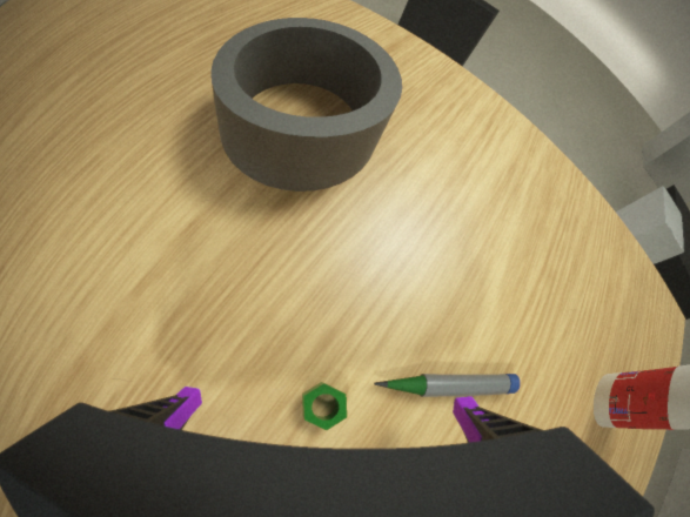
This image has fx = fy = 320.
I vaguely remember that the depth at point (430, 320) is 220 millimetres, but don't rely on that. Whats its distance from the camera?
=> roughly 167 millimetres
